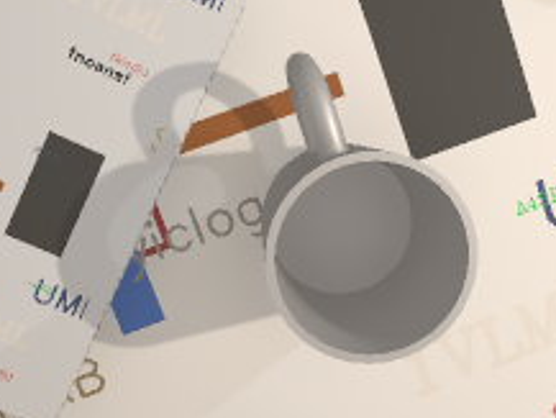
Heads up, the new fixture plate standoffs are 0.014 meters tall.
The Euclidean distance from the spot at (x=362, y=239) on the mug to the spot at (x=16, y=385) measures 0.156 meters.
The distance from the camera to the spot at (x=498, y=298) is 0.309 meters.
